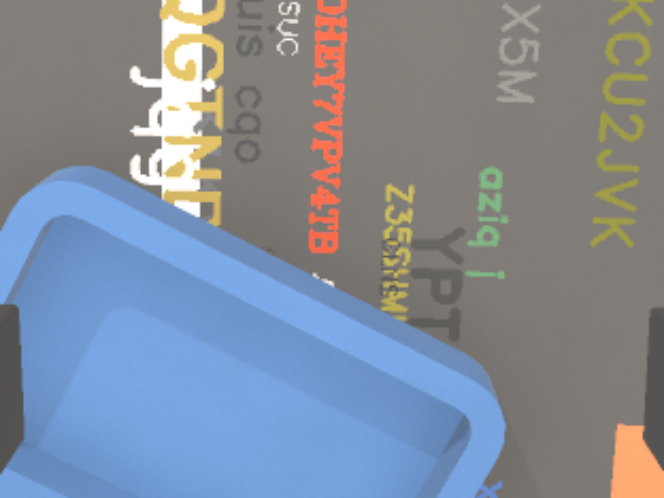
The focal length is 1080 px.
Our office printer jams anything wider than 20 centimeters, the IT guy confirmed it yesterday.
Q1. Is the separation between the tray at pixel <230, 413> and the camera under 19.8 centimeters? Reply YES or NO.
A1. NO

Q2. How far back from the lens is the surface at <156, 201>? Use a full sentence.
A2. The camera depth at the surface at <156, 201> is 23.6 centimeters.

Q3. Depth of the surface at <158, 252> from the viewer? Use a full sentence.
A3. The distance from the camera to the surface at <158, 252> is 22.7 centimeters.

